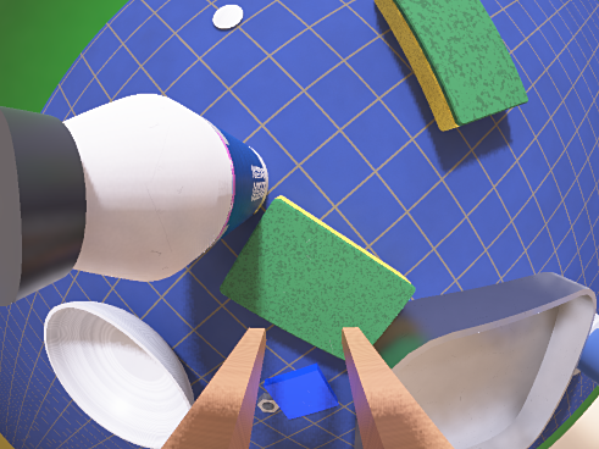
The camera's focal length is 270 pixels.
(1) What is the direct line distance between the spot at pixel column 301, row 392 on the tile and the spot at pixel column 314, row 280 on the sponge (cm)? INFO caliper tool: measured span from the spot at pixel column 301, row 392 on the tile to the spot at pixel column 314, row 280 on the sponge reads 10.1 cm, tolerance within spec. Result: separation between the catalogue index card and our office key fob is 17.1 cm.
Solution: 10.1 cm.
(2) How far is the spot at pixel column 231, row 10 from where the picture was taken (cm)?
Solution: 13.9 cm.
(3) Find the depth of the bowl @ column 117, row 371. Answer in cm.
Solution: 18.1 cm.
